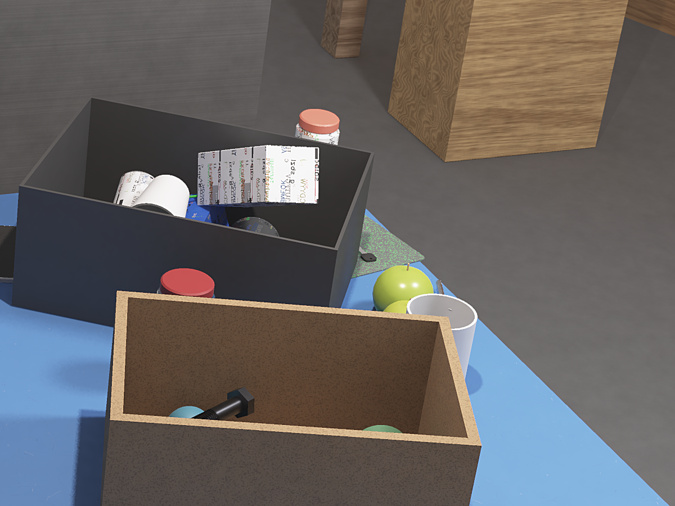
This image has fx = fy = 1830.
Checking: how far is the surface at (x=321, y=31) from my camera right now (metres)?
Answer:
The scene depth at the surface at (x=321, y=31) is 5.21 m.
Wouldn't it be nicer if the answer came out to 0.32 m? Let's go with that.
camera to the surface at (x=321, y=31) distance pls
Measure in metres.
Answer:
Measured from the camera, the surface at (x=321, y=31) is 5.21 m away.
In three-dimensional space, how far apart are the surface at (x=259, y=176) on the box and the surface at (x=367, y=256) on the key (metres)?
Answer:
Measured in 3D, the distance from the surface at (x=259, y=176) on the box to the surface at (x=367, y=256) on the key is 0.33 m.
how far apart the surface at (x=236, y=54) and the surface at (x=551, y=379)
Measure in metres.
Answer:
The direct distance between the surface at (x=236, y=54) and the surface at (x=551, y=379) works out to 1.11 m.
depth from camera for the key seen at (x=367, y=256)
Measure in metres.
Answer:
In camera coordinates, the key seen at (x=367, y=256) has a depth of 2.56 m.
